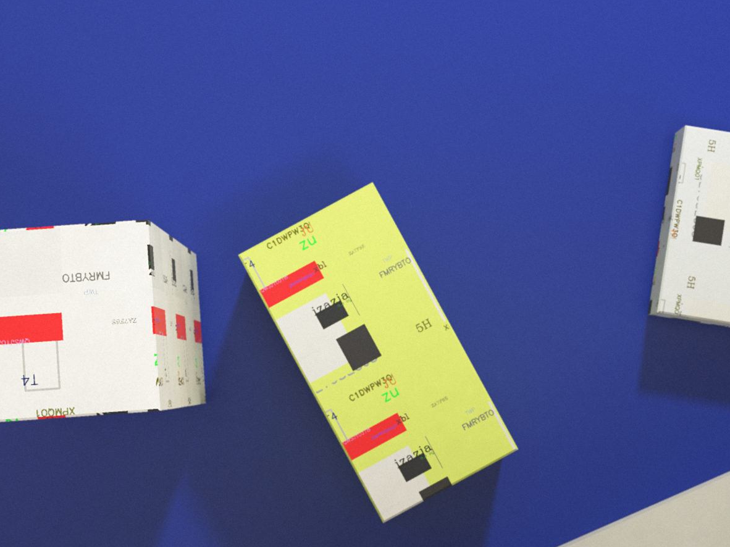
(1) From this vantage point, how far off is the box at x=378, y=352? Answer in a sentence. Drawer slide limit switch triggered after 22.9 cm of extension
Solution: It's about 83.2 cm away.
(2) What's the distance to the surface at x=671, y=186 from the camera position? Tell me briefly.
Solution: Maybe 89.8 cm.
